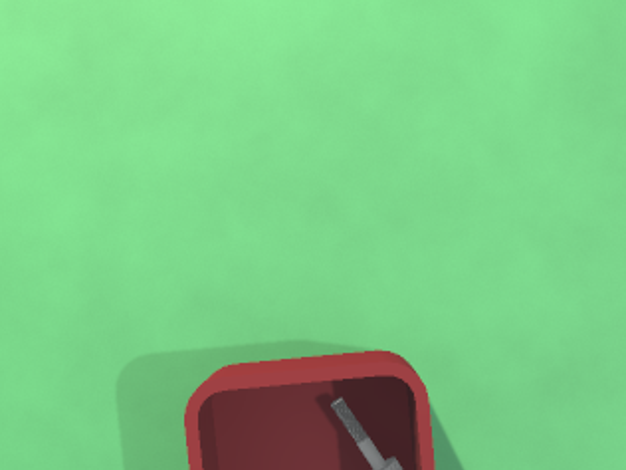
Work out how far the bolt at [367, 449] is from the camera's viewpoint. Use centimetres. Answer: 35.7 centimetres
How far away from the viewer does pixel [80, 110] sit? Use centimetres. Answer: 37.6 centimetres
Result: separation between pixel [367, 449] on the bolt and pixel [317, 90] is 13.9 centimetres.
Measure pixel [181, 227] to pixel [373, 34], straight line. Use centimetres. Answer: 10.5 centimetres
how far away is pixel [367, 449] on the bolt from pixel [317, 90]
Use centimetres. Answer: 13.9 centimetres
